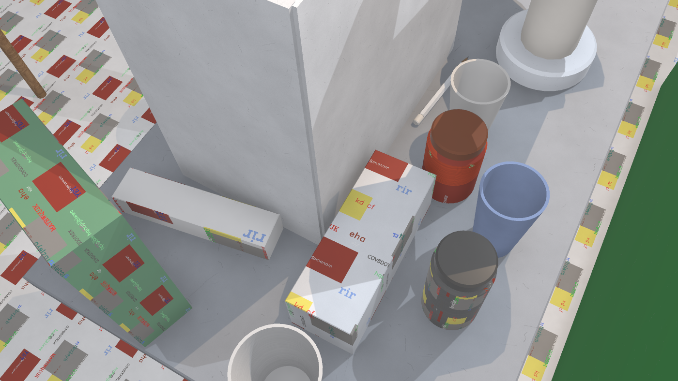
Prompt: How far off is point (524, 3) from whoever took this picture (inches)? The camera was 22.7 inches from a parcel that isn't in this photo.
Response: 33.5

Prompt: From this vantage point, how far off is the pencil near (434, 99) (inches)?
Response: 29.8

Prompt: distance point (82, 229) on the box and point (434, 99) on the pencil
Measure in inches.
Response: 18.5

